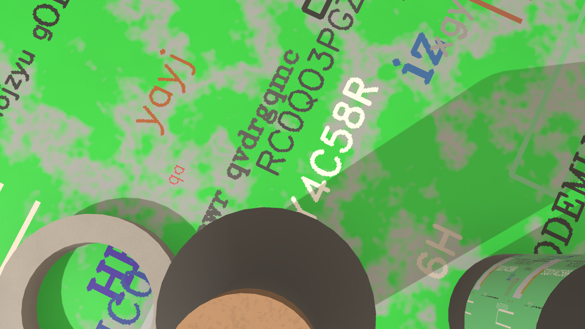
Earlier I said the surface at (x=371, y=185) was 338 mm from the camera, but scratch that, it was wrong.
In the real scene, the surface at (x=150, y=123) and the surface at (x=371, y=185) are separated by 144 mm, point to point.
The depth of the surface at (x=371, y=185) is 432 mm.
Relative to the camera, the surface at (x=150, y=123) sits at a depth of 436 mm.
